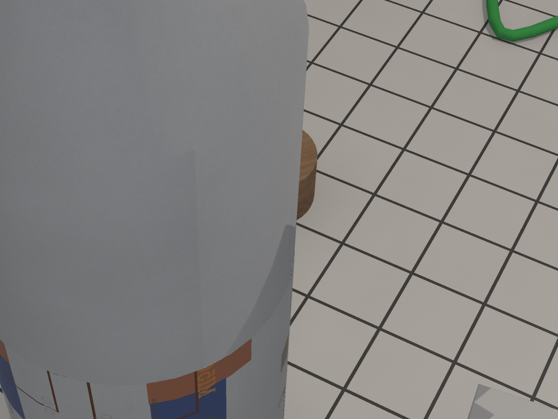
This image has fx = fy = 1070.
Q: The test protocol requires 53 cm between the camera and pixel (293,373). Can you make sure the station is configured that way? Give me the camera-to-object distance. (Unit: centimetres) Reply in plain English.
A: About 44.7 cm from the camera.
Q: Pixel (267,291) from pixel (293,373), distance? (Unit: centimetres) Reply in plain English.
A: 18.8 cm
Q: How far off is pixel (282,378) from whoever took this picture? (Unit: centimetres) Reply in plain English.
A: About 31.8 cm from the camera.
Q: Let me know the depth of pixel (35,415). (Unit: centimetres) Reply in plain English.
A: Close to 28.8 cm.
